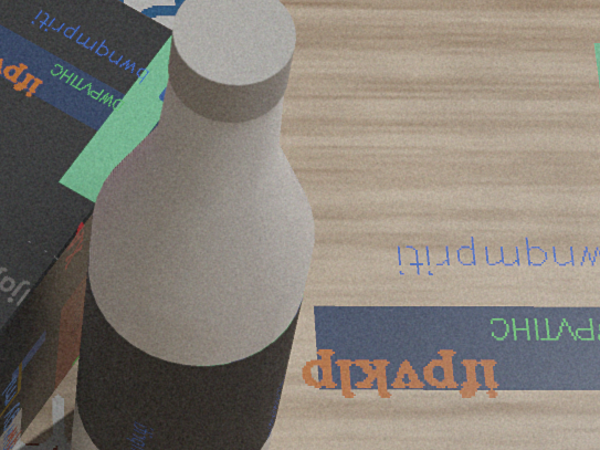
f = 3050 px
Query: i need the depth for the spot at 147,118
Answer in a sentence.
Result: That's 891 mm.
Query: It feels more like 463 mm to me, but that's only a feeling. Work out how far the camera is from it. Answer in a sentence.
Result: That's 891 mm.
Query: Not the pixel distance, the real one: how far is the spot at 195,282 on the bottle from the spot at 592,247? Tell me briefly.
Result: About 232 mm.
